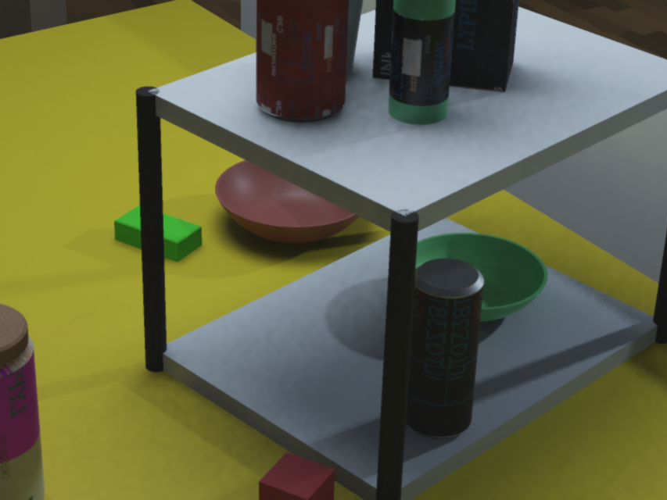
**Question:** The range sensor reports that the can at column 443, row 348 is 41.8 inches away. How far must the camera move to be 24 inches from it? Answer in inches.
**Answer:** 17.8

